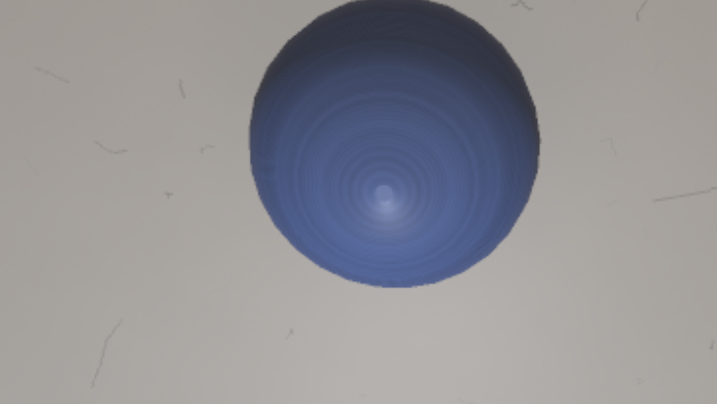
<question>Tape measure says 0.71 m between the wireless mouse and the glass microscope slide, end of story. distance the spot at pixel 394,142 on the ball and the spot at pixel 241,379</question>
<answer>0.128 m</answer>
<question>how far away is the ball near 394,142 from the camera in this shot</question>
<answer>0.156 m</answer>
